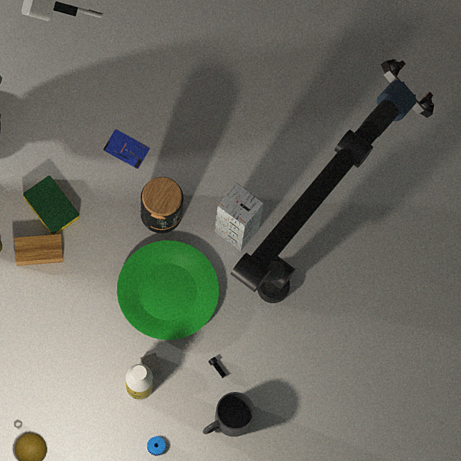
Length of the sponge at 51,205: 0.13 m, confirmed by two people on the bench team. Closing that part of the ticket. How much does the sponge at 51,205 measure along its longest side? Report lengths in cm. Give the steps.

Real size = 13.0 cm (as stated)
No estimate is needed, so the answer is 13.0 cm.
